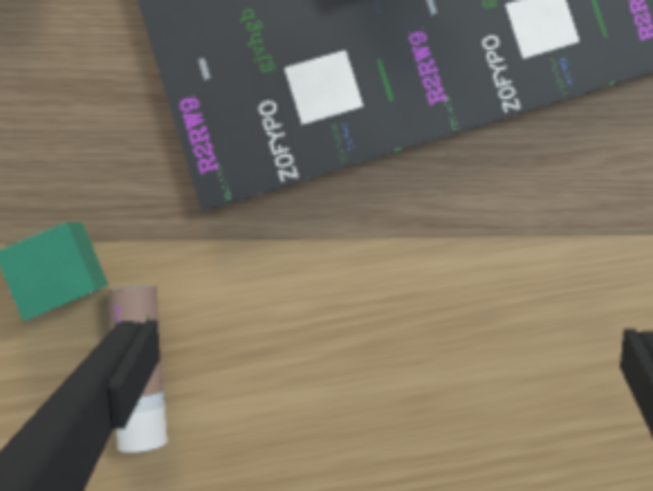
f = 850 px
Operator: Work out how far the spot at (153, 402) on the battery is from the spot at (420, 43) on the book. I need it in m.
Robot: A straight line from the spot at (153, 402) on the battery to the spot at (420, 43) on the book would be 0.202 m long.
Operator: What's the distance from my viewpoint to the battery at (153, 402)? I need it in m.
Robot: The camera depth at the battery at (153, 402) is 0.388 m.
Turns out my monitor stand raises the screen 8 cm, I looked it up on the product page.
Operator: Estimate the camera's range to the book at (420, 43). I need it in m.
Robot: The book at (420, 43) sits 0.392 m from the camera.
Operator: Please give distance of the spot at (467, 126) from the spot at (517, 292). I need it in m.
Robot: The spot at (467, 126) and the spot at (517, 292) are 0.086 m apart.
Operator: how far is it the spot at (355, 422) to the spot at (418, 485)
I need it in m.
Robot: From the spot at (355, 422) to the spot at (418, 485) it is 0.042 m.
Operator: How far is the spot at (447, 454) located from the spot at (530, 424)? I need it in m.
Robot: Measured point to point, the spot at (447, 454) and the spot at (530, 424) are 0.043 m apart.
